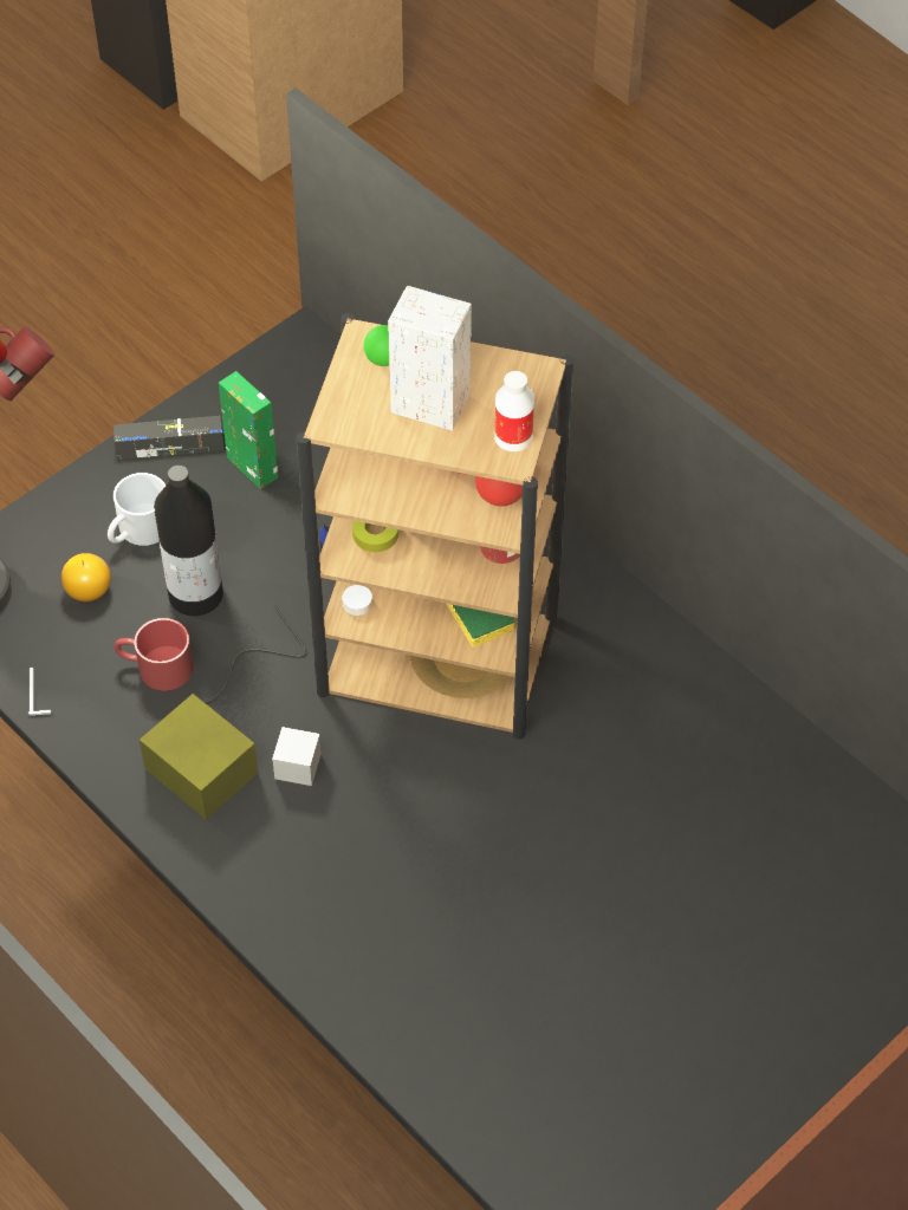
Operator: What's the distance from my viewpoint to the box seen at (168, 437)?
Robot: around 396 centimetres
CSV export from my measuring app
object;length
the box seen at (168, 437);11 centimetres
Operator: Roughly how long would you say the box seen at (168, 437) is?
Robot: 11 centimetres
